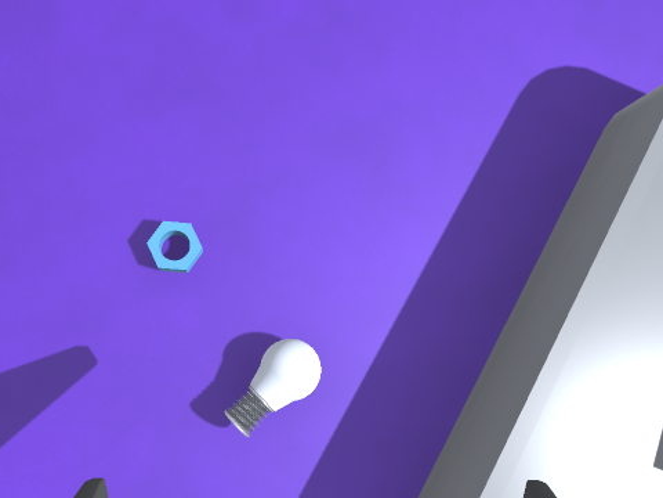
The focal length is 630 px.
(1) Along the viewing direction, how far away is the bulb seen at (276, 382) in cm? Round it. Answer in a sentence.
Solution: The bulb seen at (276, 382) has a depth from the camera of 20 cm.
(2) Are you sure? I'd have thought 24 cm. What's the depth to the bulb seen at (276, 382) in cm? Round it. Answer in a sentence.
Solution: In camera coordinates, the bulb seen at (276, 382) has a depth of 20 cm.
